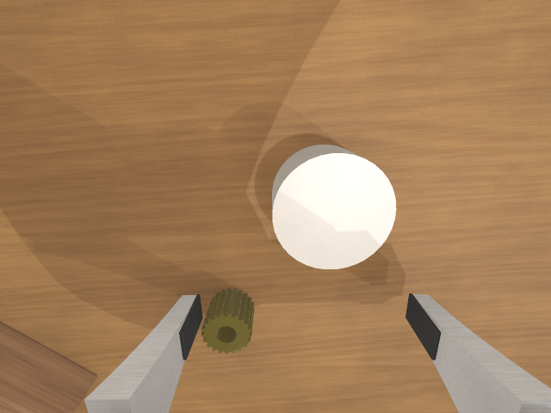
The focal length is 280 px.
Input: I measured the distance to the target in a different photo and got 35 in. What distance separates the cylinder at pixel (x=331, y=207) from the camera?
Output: Around 3.9 in.
